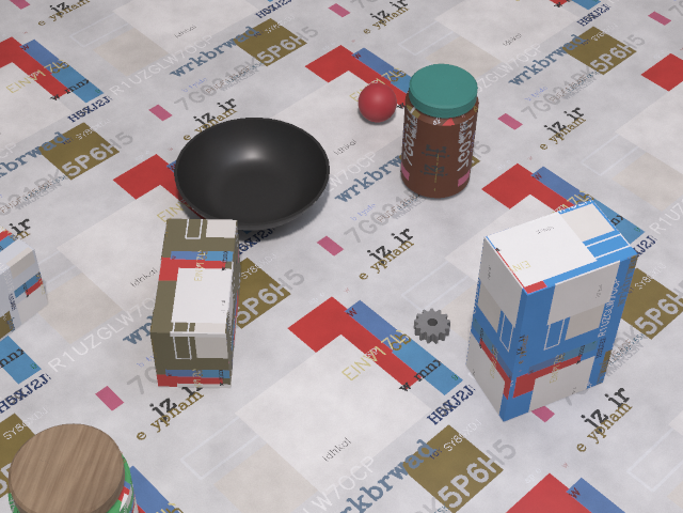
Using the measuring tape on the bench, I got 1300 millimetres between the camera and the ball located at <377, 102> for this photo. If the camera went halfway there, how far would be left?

That would be 650 millimetres.

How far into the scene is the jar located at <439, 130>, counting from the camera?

It's 1182 millimetres away.

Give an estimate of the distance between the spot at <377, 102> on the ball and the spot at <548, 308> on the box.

I get 398 millimetres.

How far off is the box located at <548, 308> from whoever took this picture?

The depth is 978 millimetres.

